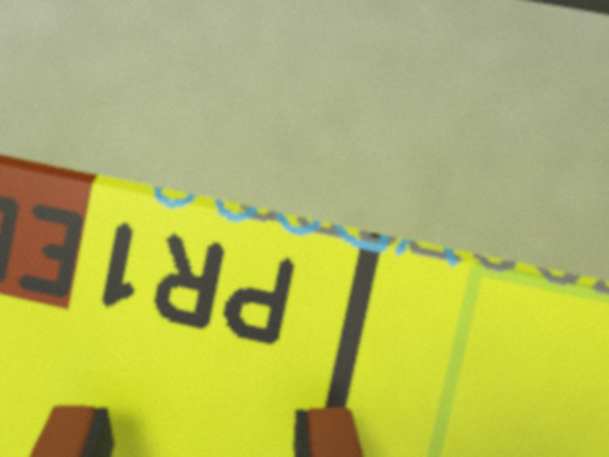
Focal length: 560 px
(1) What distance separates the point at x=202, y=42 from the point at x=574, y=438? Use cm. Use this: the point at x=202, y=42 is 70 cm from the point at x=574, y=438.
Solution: 70
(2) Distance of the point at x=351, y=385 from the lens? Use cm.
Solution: 11.1
